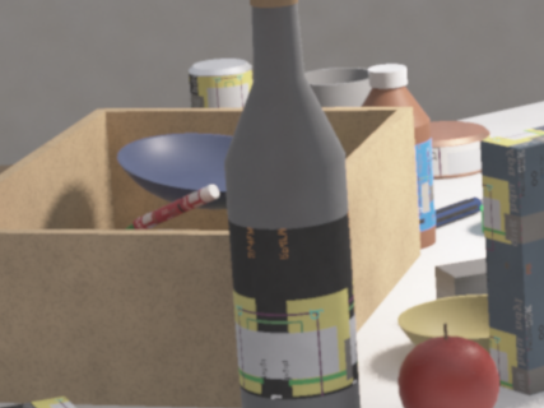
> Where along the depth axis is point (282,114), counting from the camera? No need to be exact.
Its depth is about 1.7 m.
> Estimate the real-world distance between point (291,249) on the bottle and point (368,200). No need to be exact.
That's roughly 0.3 m.
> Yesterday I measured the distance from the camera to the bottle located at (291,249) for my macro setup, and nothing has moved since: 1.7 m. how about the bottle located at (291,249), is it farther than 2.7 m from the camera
No
